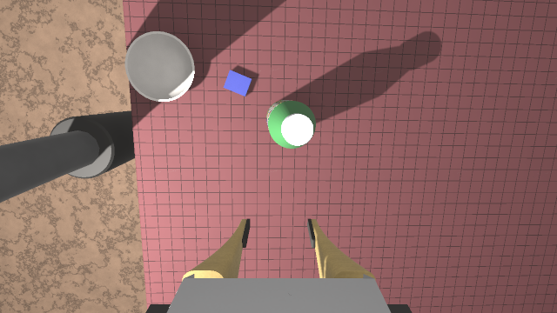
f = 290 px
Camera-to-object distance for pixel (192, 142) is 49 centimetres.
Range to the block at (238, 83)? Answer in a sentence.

The block at (238, 83) is at a depth of 46 centimetres.

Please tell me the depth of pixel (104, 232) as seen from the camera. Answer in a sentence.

The depth of pixel (104, 232) is 149.8 centimetres.

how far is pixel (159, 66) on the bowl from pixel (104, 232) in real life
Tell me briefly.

Straight-line distance, pixel (159, 66) on the bowl to pixel (104, 232): 136.4 centimetres.

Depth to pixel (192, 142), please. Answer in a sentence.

The camera is separated from pixel (192, 142) by 49 centimetres.

